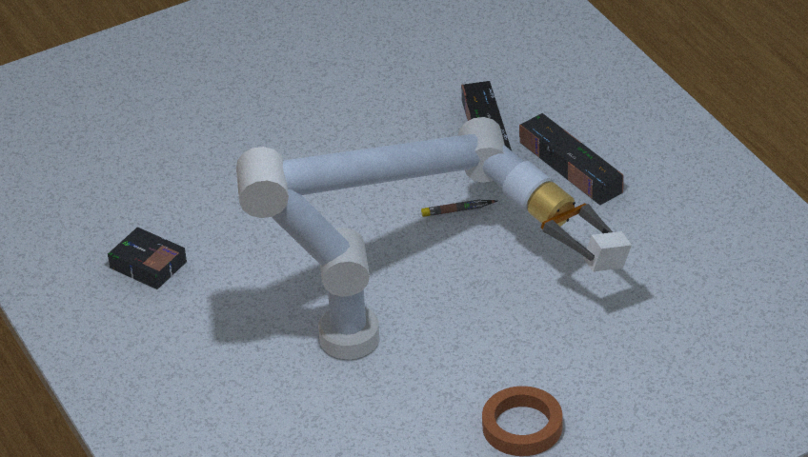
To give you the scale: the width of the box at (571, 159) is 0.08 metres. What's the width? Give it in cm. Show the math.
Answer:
Physical span ≈ 8.0 cm (as stated)
Answer: 8.0 cm
